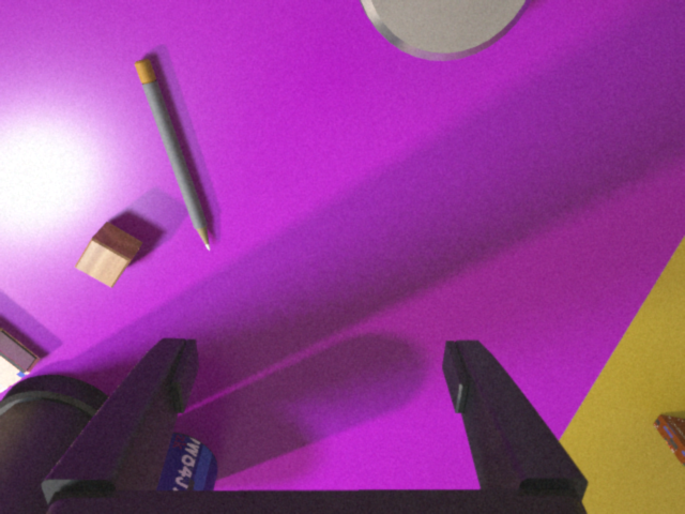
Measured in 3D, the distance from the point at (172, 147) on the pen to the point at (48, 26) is 3.3 inches.
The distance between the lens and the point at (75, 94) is 11.2 inches.
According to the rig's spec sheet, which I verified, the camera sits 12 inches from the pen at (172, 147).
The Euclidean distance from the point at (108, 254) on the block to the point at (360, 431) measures 9.5 inches.
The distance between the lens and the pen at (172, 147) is 12 inches.
